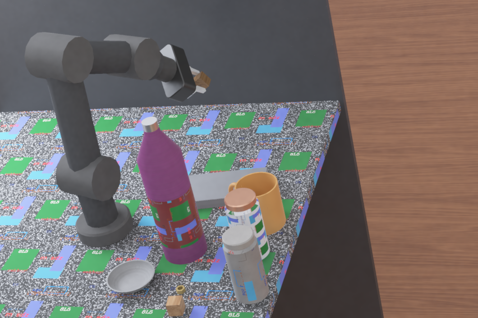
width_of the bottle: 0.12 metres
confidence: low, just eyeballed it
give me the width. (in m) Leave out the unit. 0.09
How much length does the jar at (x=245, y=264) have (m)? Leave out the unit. 0.15
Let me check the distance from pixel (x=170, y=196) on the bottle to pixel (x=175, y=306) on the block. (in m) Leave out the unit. 0.21
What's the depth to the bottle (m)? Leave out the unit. 2.11
